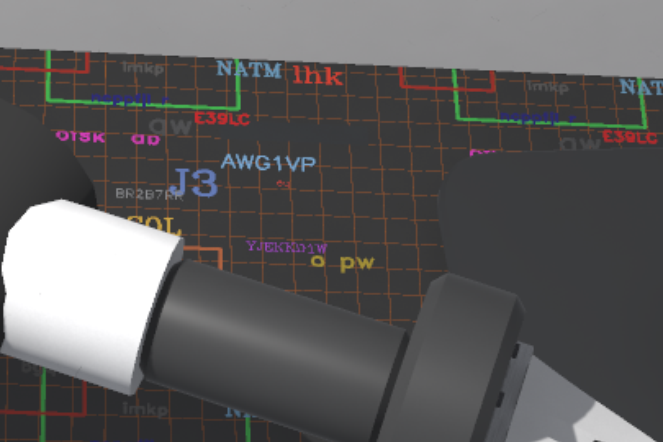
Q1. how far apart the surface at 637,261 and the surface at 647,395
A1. Straight line: 6.4cm.

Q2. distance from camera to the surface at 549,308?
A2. Somewhere near 131.8cm.

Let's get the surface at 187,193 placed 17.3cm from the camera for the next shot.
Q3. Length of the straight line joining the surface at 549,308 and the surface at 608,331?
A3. About 2.4cm apart.

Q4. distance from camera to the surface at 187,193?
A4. Estimated at 134.2cm.

